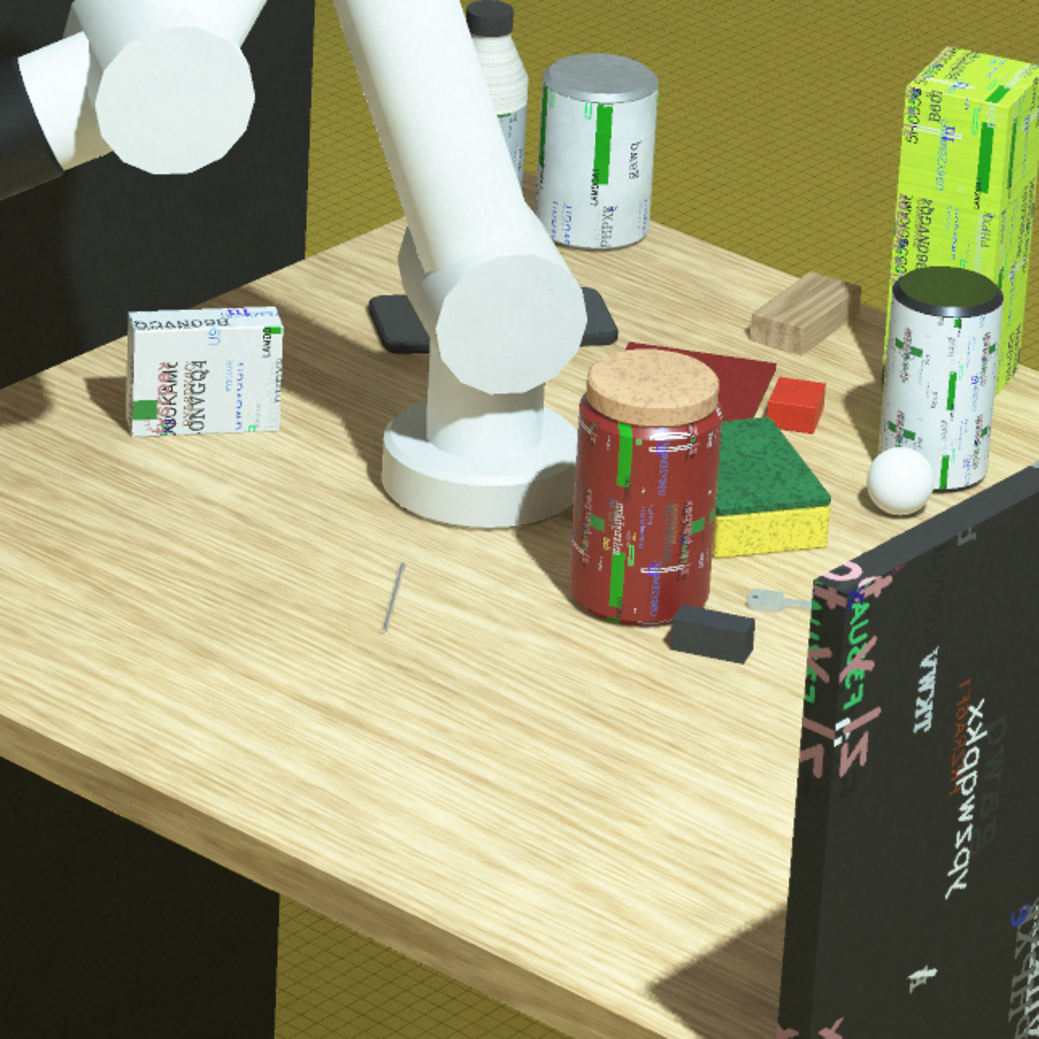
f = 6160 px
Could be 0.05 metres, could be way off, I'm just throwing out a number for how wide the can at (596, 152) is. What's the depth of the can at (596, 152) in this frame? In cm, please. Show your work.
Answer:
True size ~ 7.2 cm
Endpoints: (539, 149), (652, 156)
Size in pixels = sqrt((652 - 539)**2 + (156 - 149)**2) = 113 px
Depth = focal length * true size / size in pixels = 6160 * 7.2 / 113 = 392.5 cm
